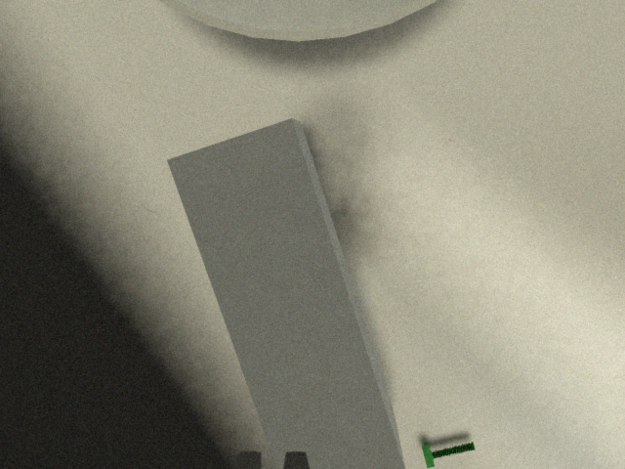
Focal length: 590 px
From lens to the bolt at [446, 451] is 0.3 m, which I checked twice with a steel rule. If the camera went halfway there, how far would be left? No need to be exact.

0.15 m

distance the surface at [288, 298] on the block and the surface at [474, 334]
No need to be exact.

0.11 m

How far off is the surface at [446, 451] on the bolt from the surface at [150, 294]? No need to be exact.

0.17 m

